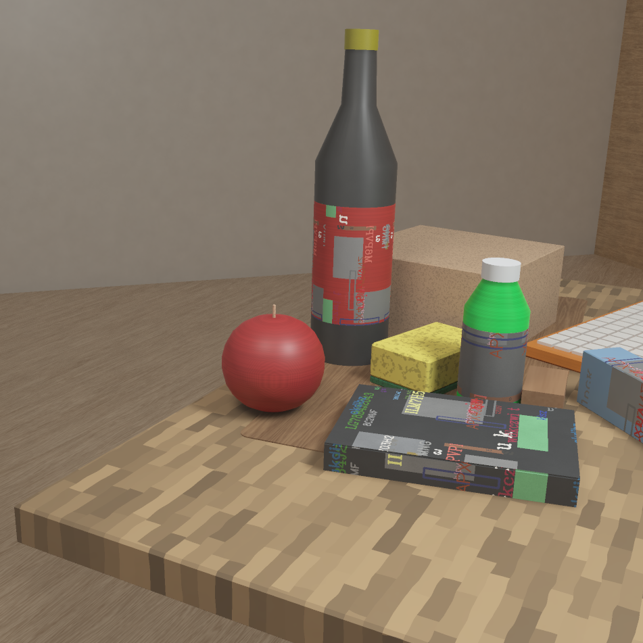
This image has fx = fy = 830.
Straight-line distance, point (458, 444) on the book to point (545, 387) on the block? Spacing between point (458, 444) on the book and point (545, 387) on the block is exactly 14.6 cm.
14.6 cm
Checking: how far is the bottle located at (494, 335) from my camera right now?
71.8 cm
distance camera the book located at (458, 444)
64.1 cm
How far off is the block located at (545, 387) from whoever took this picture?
74.5 cm
